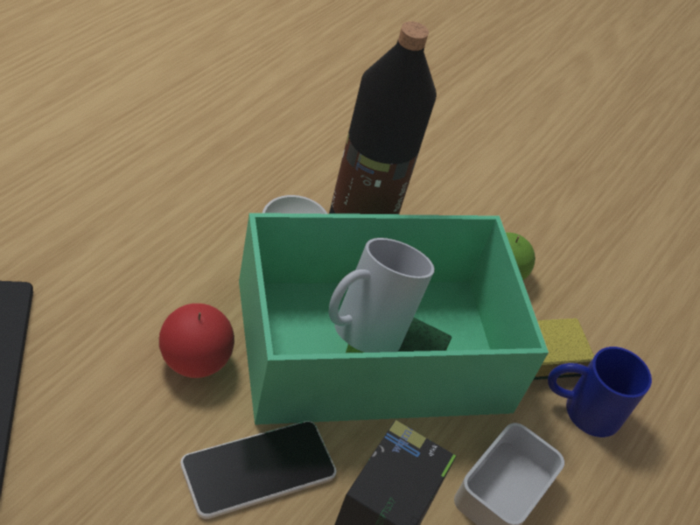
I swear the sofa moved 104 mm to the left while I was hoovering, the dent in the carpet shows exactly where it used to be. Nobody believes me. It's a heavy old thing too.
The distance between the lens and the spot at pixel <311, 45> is 1484 mm.
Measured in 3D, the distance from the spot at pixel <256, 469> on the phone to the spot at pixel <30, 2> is 850 mm.
